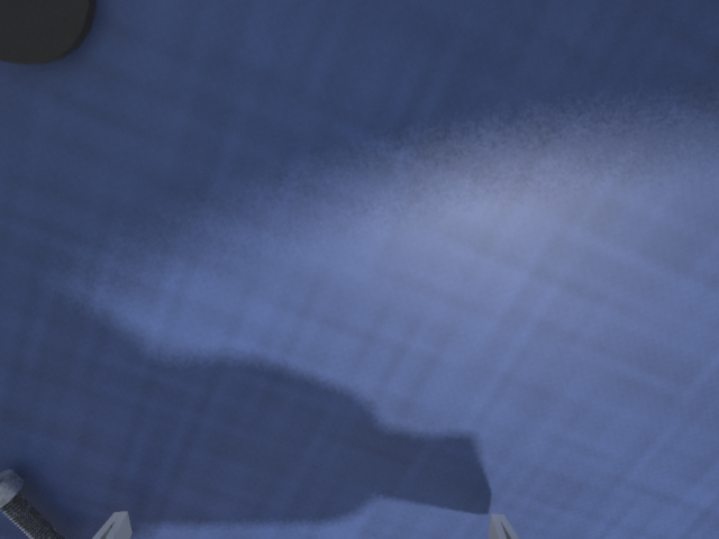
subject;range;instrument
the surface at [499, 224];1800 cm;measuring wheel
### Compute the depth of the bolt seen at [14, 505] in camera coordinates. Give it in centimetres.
11.9 cm

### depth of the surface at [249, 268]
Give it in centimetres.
10.4 cm

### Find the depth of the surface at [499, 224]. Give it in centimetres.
It looks closer to 10.1 cm, so I'd double-check that 1800 cm.

